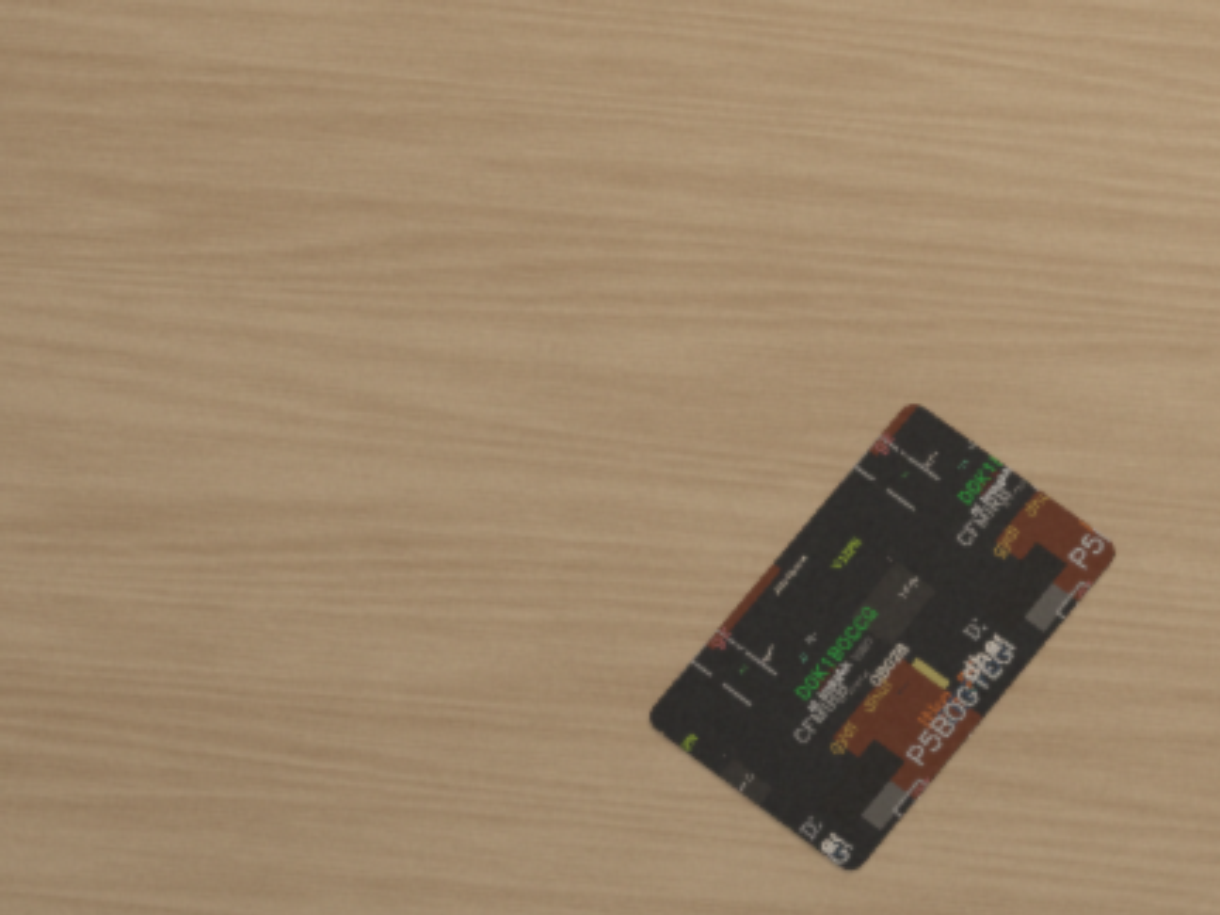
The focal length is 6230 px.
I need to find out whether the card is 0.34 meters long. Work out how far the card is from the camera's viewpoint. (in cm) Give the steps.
True span ≈ 8.5 cm
Edges: (749, 795), (1015, 472)
Apparent span = √((1015 − 749)² + (795 − 472)²) = 418 px
Depth = focal length × true span ÷ apparent span = 6230 × 8.5 ÷ 418 = 126.7 cm
